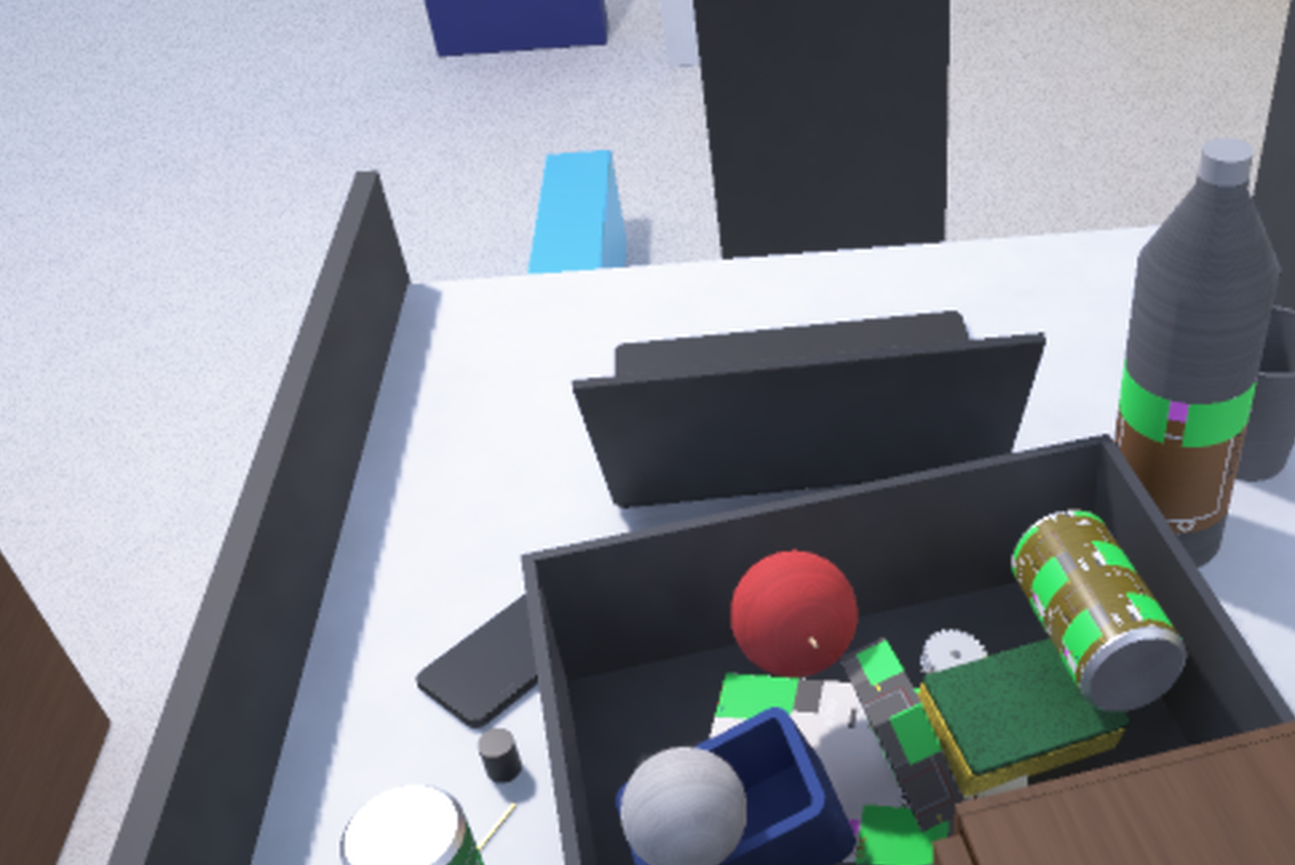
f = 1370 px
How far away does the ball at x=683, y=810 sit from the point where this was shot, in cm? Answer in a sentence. I'd estimate 69.4 cm.
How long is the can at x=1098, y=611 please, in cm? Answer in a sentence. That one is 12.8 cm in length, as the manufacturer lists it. It's 12.8 cm.
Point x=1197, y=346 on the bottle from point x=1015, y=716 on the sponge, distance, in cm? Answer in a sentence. I get 25.3 cm.
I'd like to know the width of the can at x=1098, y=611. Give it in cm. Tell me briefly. 6.1 cm wide.
